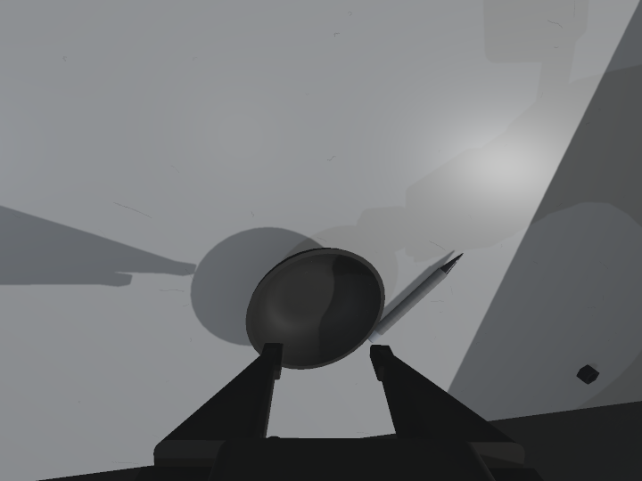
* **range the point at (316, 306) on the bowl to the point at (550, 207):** 8.1 in
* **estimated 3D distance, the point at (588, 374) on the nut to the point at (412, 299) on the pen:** 11.7 in
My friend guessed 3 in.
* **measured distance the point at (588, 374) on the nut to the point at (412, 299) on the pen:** 11.7 in
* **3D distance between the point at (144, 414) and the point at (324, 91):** 9.7 in
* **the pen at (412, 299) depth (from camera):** 9.8 in
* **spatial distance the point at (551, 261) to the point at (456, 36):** 8.5 in
